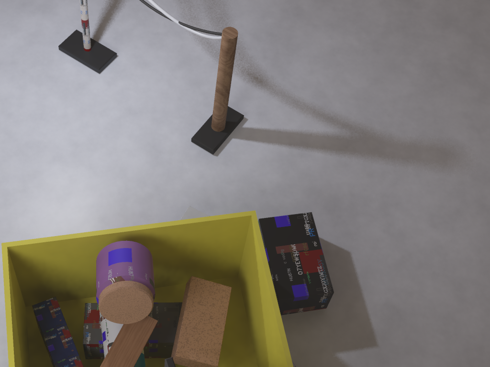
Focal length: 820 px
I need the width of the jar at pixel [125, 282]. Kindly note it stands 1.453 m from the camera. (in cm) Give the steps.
Depth ≈ 145.3 cm, as given
Opposite edges: (96, 282), (154, 282)
Size in the image = 154 - 96 = 58 px
Actual size = depth × size in the image / focal length = 145.3 × 58 / 820 = 10.3 cm
